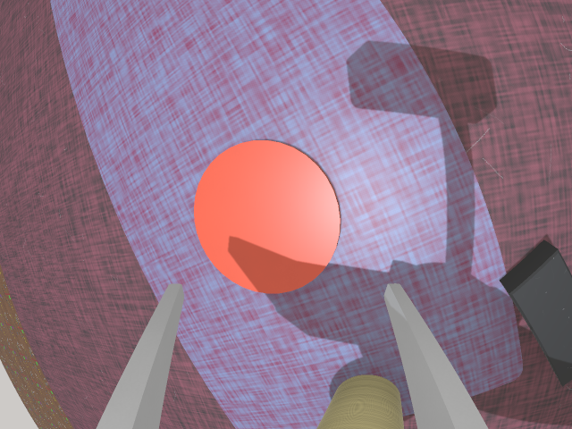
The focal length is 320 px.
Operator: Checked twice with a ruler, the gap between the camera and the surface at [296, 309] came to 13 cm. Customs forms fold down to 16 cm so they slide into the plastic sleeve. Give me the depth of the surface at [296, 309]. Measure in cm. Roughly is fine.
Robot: 13
